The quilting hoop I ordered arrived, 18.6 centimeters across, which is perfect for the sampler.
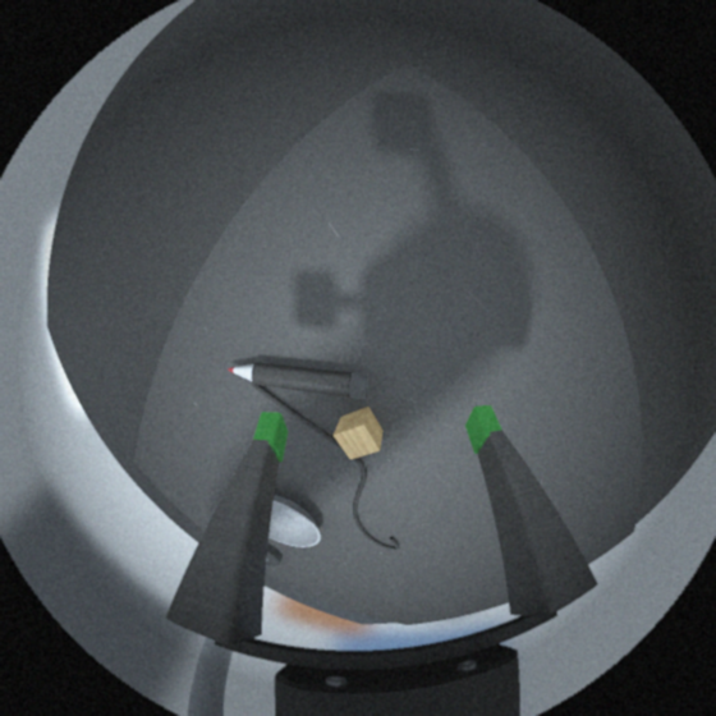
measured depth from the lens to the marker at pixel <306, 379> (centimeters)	18.2
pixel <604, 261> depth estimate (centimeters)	73.4
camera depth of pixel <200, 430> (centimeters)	25.4
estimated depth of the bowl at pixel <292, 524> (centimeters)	28.1
